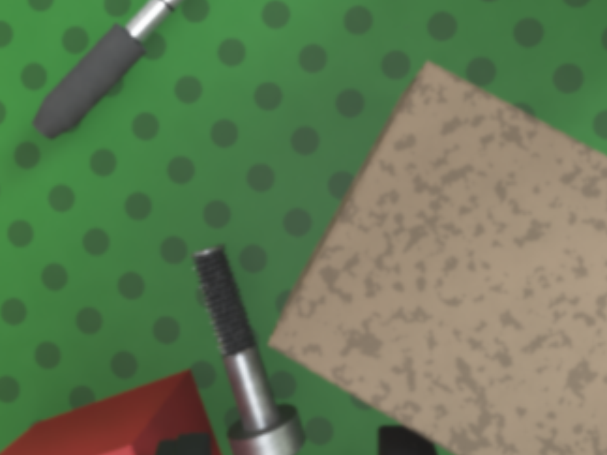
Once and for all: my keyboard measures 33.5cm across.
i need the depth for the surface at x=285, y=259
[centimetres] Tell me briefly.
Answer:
I'd say 16.7cm.
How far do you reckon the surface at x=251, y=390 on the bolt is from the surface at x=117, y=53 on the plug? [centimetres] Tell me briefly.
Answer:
Roughly 9.3cm in a straight line.
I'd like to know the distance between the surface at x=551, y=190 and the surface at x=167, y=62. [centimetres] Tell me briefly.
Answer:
~10.6cm
